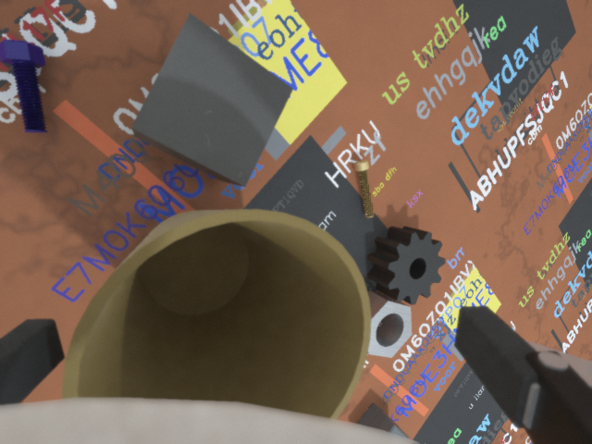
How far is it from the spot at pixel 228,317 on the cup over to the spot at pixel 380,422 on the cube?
154 millimeters
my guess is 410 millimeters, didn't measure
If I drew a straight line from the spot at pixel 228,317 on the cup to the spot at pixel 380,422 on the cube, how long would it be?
154 millimeters
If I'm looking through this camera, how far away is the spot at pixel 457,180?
254 millimeters
